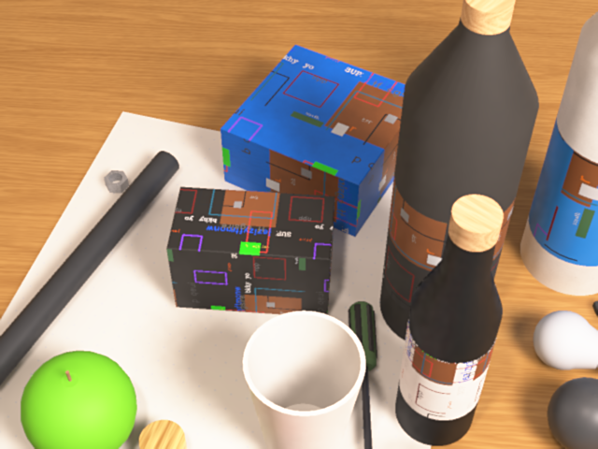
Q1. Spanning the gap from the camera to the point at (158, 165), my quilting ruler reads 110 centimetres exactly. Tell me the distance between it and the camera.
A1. 110 centimetres.

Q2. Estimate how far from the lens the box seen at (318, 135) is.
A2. 105.5 centimetres.

